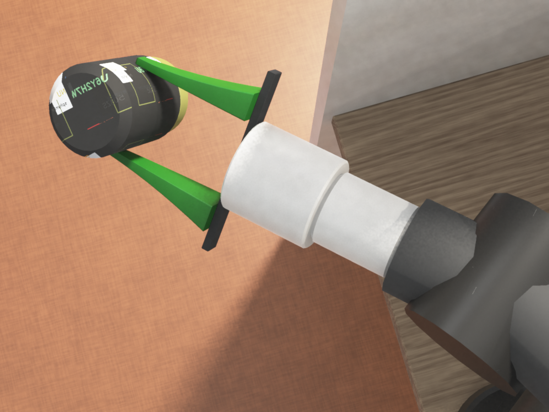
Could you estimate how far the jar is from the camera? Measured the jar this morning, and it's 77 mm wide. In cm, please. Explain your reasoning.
True size ≈ 7.7 cm, as given
Opposite edges: (104, 60), (132, 147)
Size in the image = sqrt((132 - 104)^2 + (147 - 60)^2) = 91 px
Focal length ≈ 1000 px
Distance from the camera = focal length * true size / size in the image = 1000 * 7.7 / 91 = 84.6 cm
